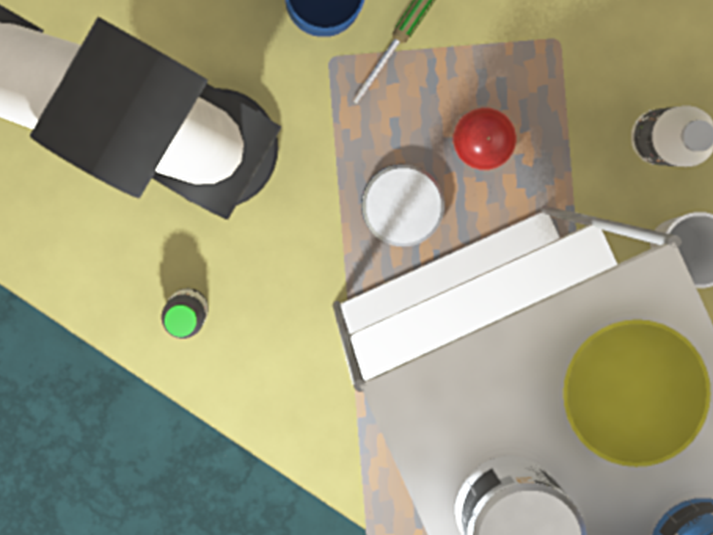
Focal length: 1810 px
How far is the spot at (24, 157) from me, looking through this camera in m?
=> 1.88 m
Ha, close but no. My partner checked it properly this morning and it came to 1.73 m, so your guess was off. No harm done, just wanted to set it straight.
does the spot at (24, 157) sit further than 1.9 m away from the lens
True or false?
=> False
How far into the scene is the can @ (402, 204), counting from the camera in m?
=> 1.71 m
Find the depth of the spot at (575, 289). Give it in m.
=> 1.16 m
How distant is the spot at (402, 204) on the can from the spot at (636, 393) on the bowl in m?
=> 0.58 m
